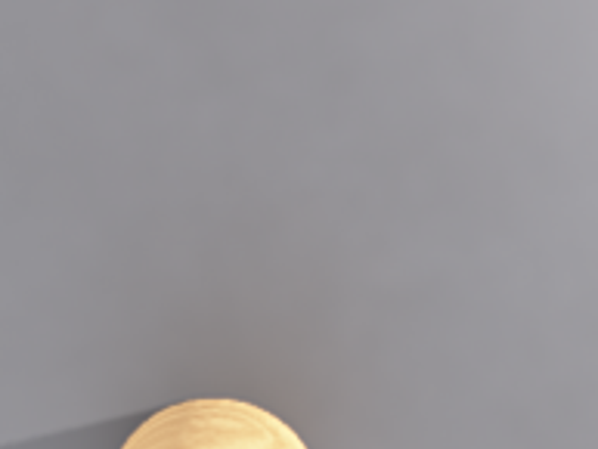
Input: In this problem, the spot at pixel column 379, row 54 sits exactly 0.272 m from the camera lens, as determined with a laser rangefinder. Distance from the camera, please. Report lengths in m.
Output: 0.272 m
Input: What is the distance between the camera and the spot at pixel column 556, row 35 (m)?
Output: ~0.272 m
